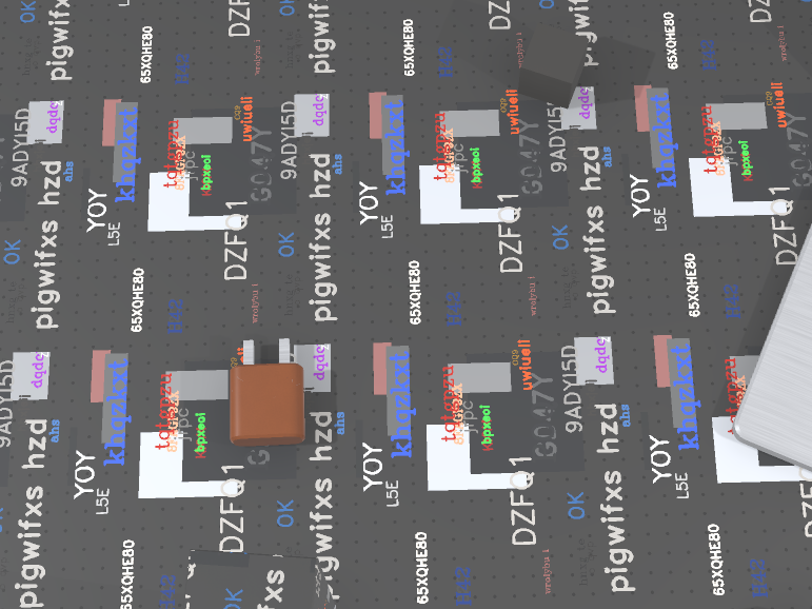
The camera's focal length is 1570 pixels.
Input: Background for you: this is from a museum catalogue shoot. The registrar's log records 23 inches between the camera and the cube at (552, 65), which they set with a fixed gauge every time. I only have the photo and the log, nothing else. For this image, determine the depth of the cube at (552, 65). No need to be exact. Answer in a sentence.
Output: That's 23 inches.
